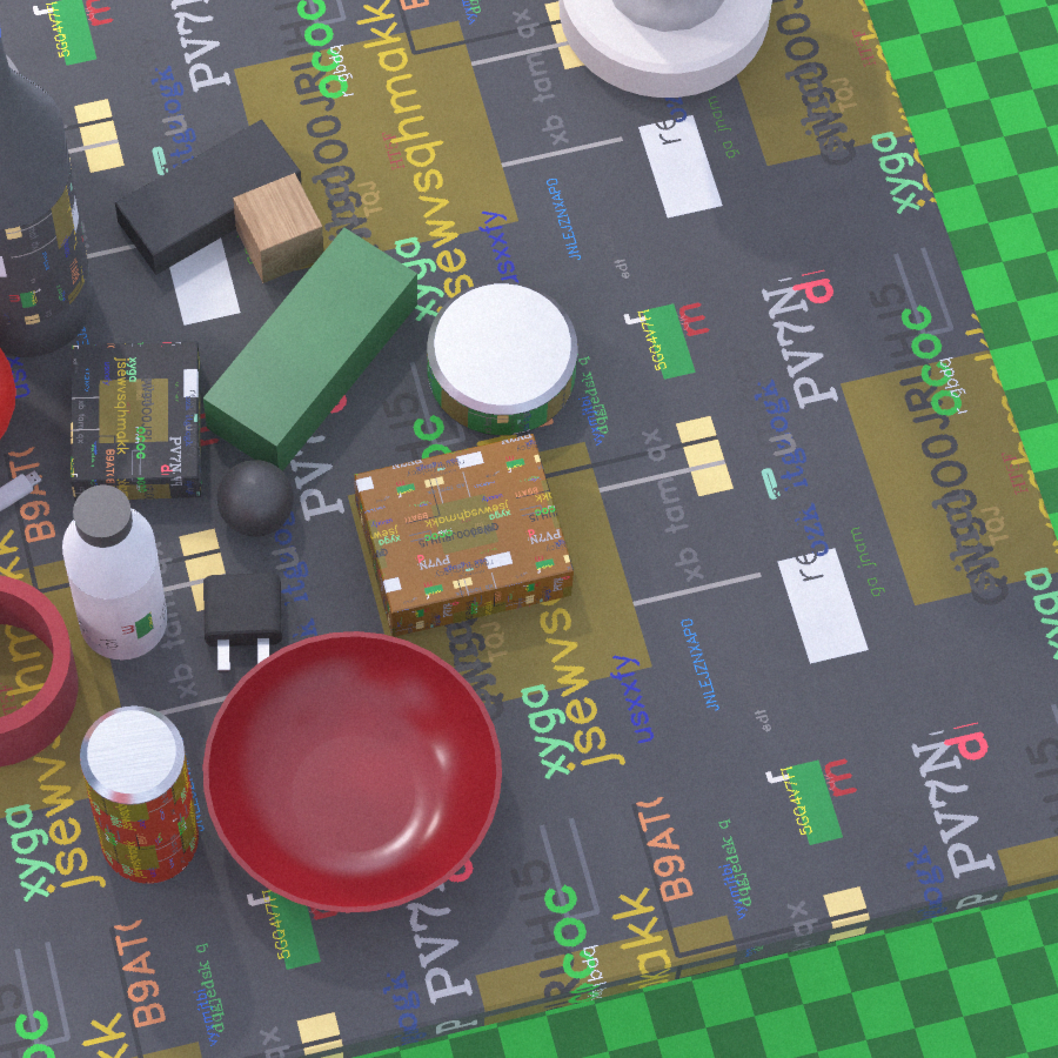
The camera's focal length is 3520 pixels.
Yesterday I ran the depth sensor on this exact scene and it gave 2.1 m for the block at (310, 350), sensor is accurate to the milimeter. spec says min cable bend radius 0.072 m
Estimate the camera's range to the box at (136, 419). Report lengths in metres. 2.1
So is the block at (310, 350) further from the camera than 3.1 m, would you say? No
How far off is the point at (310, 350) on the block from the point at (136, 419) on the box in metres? 0.1
